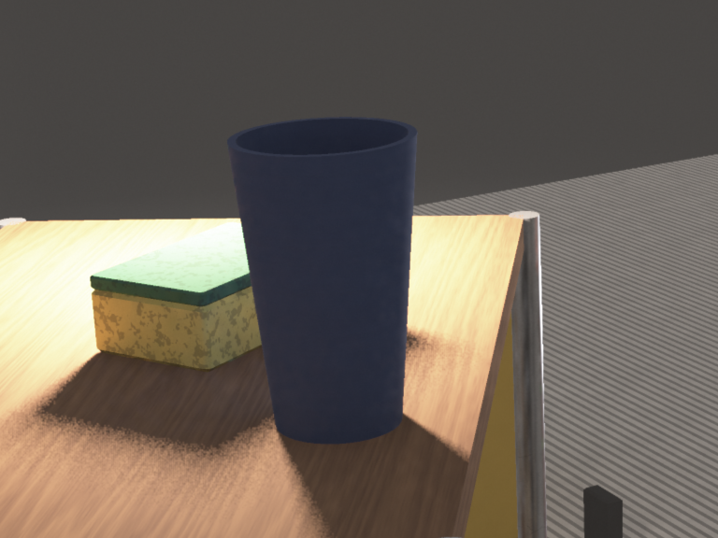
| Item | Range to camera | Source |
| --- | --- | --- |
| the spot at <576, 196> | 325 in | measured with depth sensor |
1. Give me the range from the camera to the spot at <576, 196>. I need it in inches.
325
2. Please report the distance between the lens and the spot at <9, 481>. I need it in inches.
31.5
